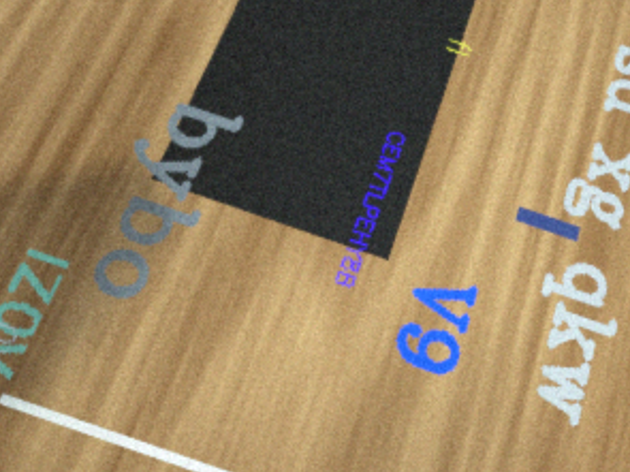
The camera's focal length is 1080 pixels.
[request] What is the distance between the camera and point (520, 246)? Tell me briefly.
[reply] The depth of point (520, 246) is 27.5 cm.
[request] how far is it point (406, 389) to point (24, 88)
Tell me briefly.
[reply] From point (406, 389) to point (24, 88) it is 12.4 cm.
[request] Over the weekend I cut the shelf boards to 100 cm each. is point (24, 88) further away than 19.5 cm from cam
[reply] yes
